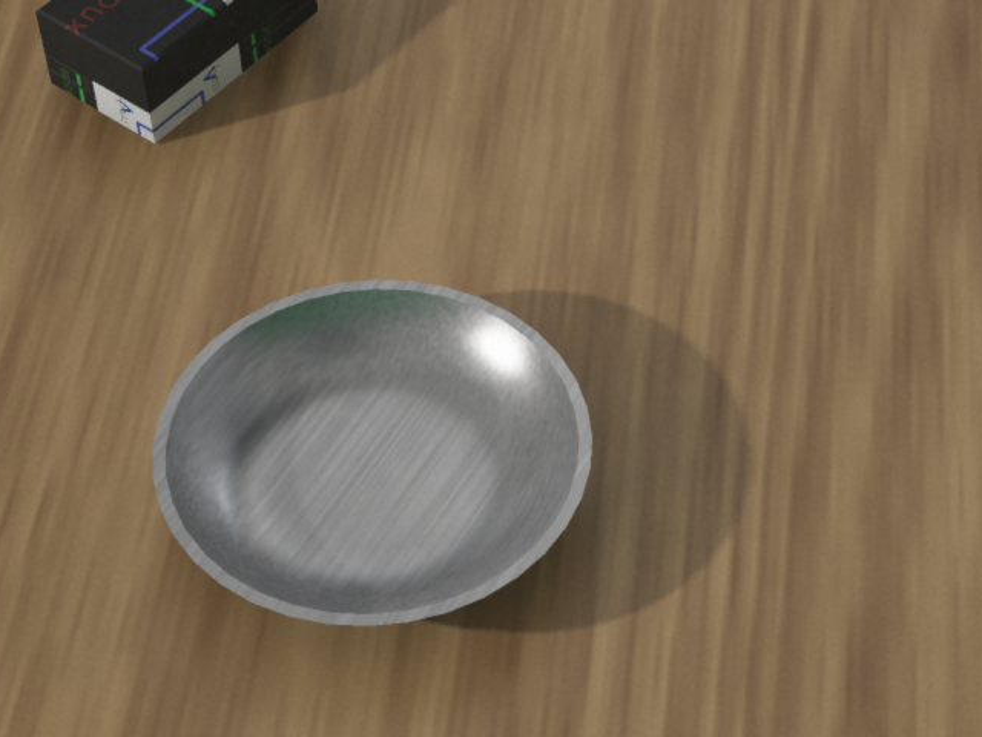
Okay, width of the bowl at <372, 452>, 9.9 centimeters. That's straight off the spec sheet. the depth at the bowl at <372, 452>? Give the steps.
True span ≈ 9.9 cm, as given
Endpoints: (154, 472), (590, 432)
Span in pixels = √((590 − 154)² + (472 − 432)²) = 438 px
Focal length ≈ 2360 px
Distance = focal length × true span / span in pixels = 2360 × 9.9 / 438 = 53.3 cm
